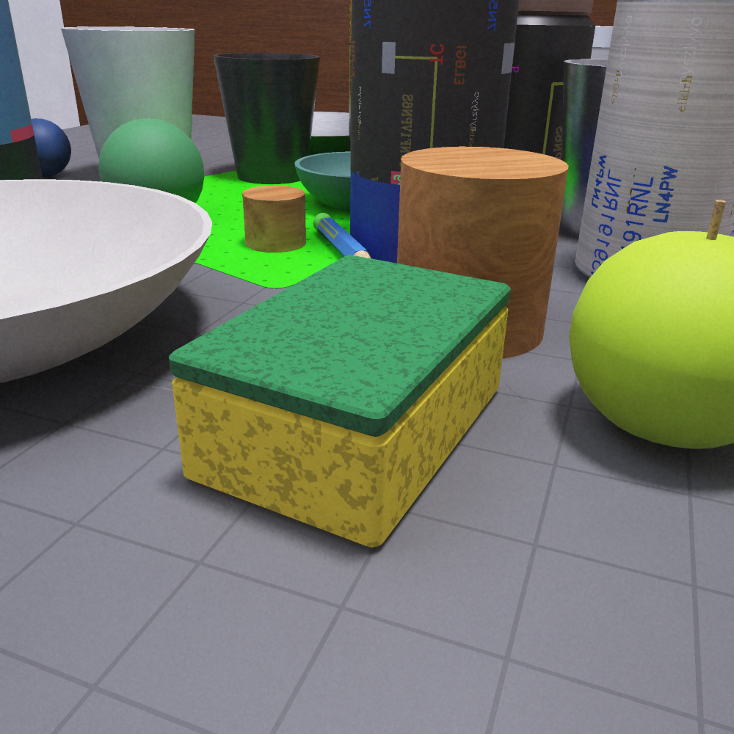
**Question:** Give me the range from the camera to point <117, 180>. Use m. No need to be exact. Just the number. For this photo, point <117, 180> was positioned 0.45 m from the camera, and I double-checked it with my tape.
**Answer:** 0.45

